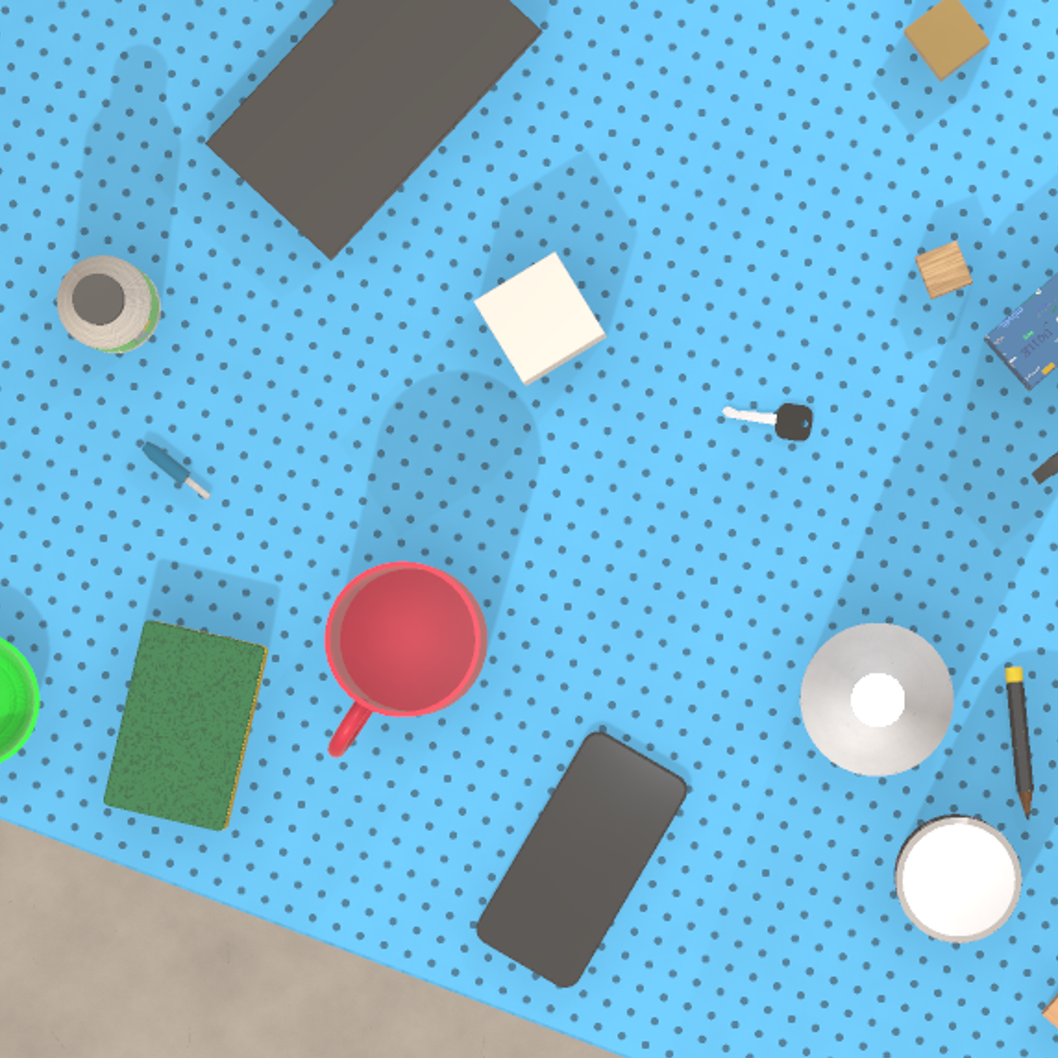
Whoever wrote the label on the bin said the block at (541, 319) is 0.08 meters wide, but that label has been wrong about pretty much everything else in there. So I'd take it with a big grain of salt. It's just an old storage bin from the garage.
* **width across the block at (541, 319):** 0.05 meters
